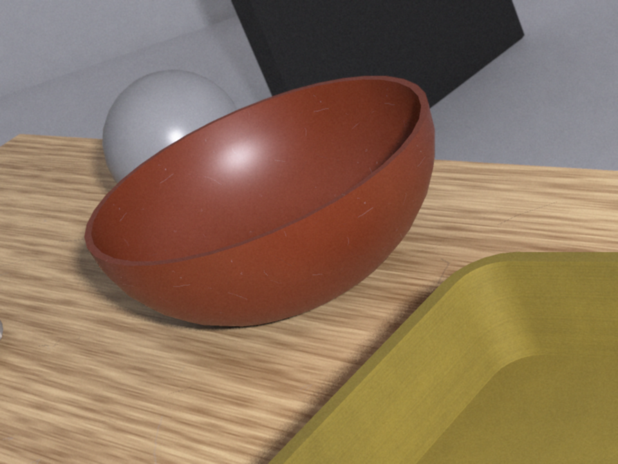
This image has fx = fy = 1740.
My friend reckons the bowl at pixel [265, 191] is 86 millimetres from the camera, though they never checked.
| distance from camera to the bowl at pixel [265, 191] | 755 millimetres |
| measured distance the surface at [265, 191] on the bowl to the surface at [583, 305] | 232 millimetres |
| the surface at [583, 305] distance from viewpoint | 553 millimetres |
